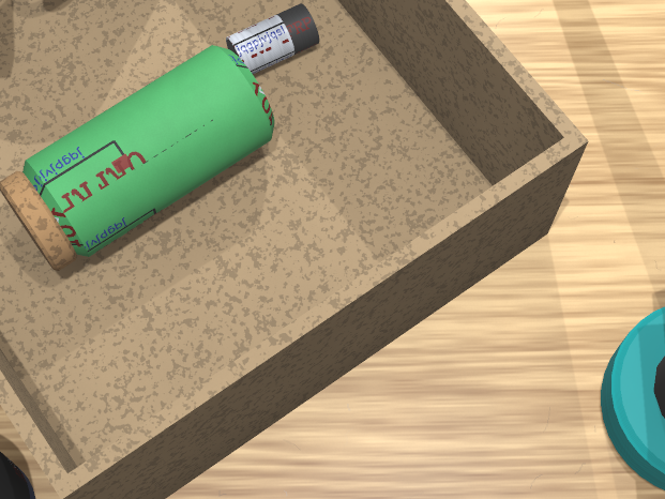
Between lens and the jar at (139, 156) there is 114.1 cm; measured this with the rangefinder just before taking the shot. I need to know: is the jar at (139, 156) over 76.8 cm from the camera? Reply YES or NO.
YES
